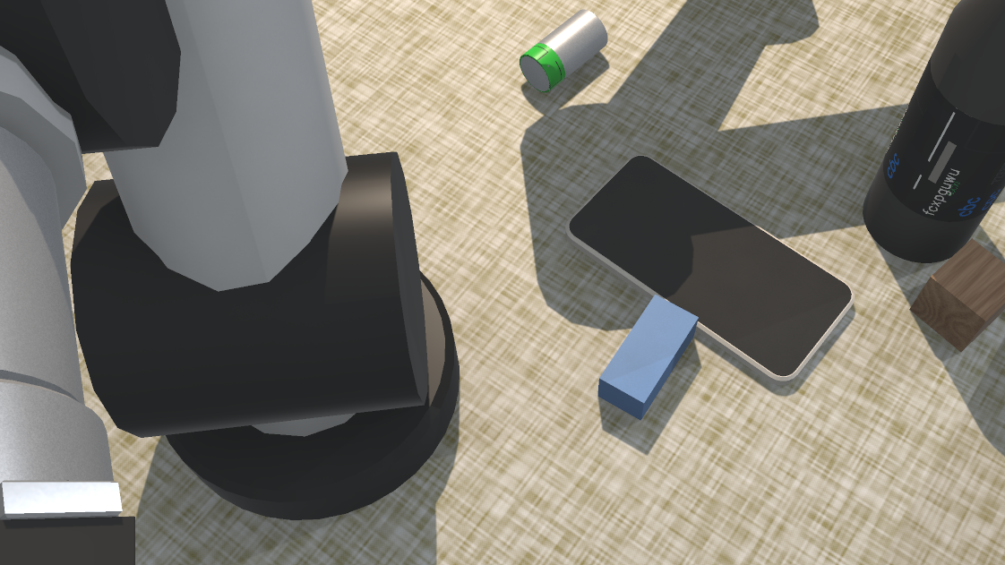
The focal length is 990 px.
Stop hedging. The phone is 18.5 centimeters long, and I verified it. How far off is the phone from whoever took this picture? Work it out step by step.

True span ≈ 18.5 cm (given)
Edges: (600, 188), (823, 342)
Span in the image = √((823 - 600)² + (342 - 188)²) = 271 px
Depth = focal length · true span / span in the image = 990 · 18.5 / 271 = 67.6 cm
